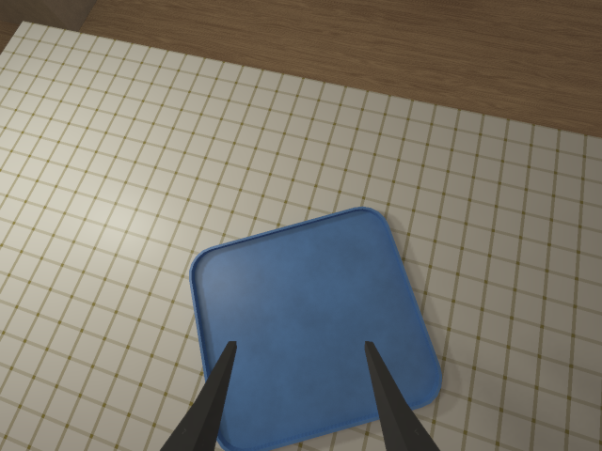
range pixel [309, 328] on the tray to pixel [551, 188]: 39cm
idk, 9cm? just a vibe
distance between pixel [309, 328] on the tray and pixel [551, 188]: 39cm
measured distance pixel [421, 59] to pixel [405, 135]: 134cm
